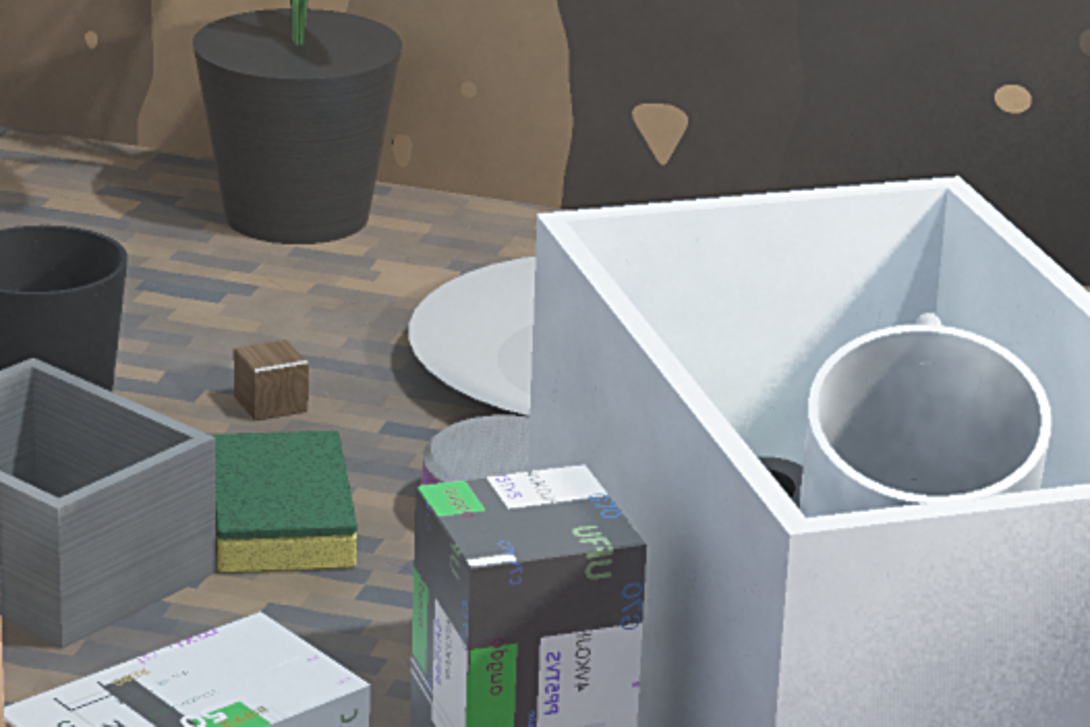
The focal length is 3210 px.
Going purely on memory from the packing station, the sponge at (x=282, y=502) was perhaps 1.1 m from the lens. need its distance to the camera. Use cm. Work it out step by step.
Real size: about 6.5 cm
Endpoints: (216, 503), (351, 499)
Size in the image = sqrt((351 - 216)^2 + (503 - 499)^2) = 135 px
Depth = focal length * real size / size in the image = 3210 * 6.5 / 135 = 154.6 cm
